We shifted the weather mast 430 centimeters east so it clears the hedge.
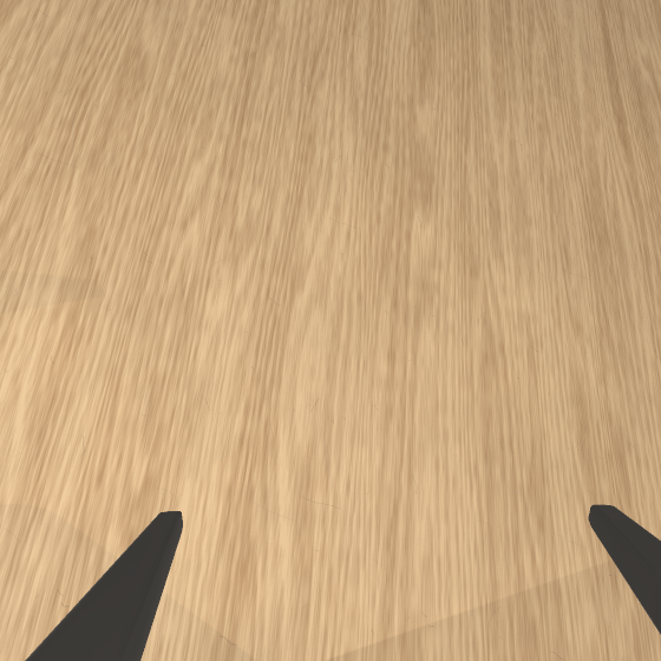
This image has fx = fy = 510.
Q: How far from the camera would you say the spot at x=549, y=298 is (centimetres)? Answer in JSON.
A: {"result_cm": 34}
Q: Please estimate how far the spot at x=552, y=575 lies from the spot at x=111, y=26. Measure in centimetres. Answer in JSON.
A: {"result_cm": 41.9}
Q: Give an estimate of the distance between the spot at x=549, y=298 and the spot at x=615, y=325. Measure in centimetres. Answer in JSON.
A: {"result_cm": 5.1}
